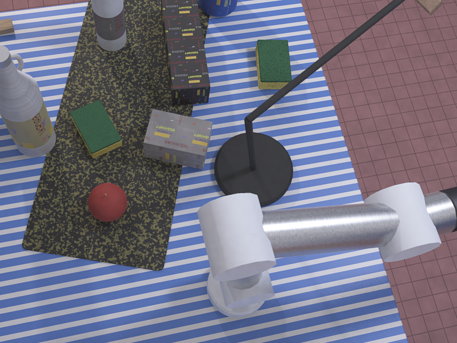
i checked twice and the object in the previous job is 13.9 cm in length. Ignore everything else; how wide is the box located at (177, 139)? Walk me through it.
Distance ≈ 118.4 cm
Edges: (146, 132), (208, 145)
Size in pixels = √((208 − 146)² + (145 − 132)²) = 63 px
Focal length ≈ 640 px
Real size = distance × size in pixels ÷ focal length = 118.4 × 63 ÷ 640 = 11.7 cm
